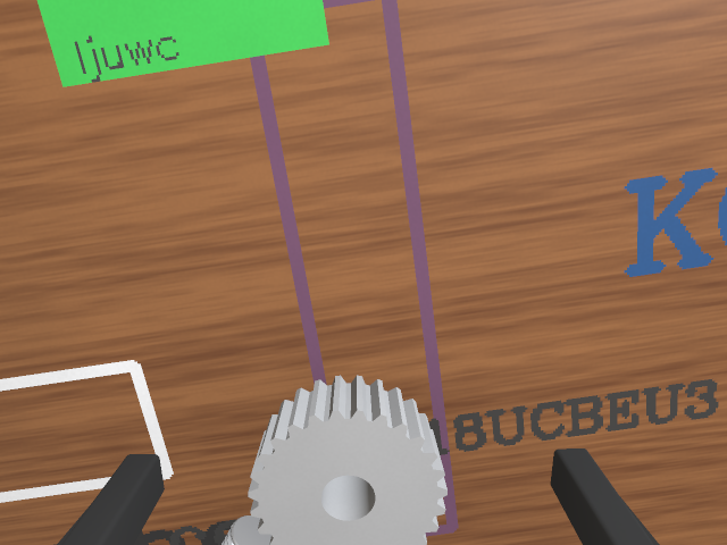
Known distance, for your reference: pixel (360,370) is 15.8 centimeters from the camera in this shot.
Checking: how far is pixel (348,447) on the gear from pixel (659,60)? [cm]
14.4 centimeters
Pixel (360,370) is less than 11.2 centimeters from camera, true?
no
